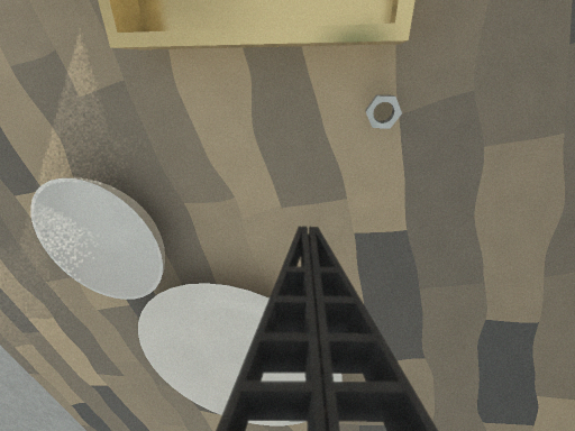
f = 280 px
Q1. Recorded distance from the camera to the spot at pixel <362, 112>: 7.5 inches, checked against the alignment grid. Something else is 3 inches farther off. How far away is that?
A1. 10.5 inches

